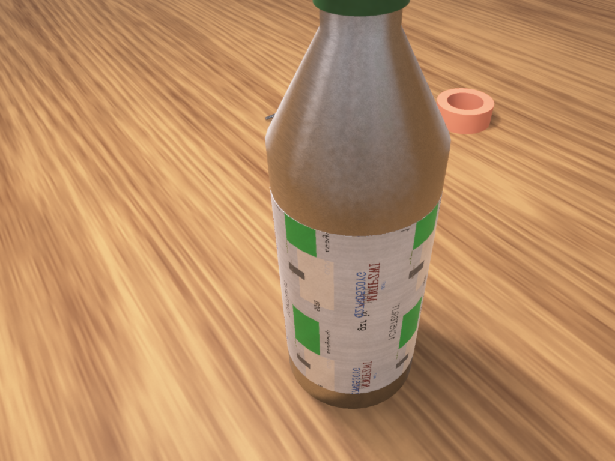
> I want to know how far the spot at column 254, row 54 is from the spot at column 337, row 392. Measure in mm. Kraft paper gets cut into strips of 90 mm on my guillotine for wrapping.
453 mm
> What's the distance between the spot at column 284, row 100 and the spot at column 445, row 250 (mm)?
200 mm
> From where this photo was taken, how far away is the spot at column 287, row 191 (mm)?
177 mm
